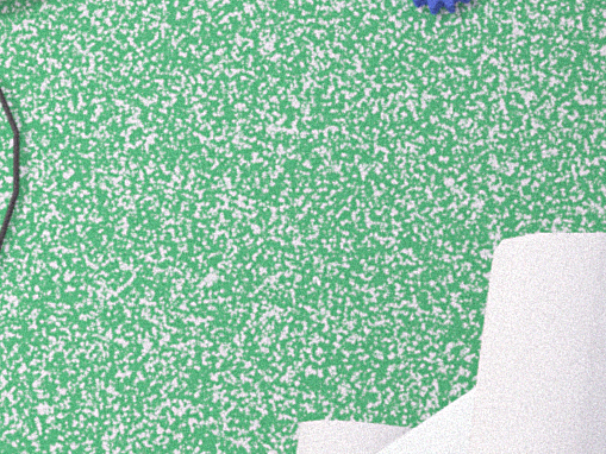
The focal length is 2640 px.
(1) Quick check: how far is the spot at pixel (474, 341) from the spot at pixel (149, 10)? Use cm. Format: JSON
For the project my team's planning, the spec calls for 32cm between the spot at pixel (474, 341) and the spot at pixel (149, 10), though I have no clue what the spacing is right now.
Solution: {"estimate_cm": 23.5}
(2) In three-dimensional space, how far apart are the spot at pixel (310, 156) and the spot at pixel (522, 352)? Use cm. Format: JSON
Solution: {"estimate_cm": 63.1}
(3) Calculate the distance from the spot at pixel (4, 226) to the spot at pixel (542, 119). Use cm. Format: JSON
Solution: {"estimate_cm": 26.8}
